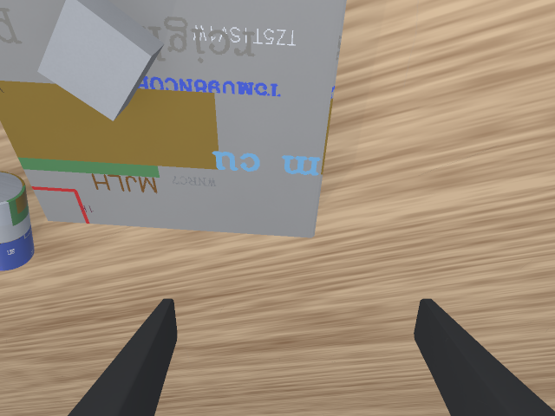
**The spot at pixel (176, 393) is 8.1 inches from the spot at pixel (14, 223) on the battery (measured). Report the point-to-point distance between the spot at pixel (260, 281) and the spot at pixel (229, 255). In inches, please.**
1

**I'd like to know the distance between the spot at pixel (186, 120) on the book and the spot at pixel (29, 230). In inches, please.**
4.3

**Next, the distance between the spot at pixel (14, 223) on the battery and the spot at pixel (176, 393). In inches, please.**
8.1

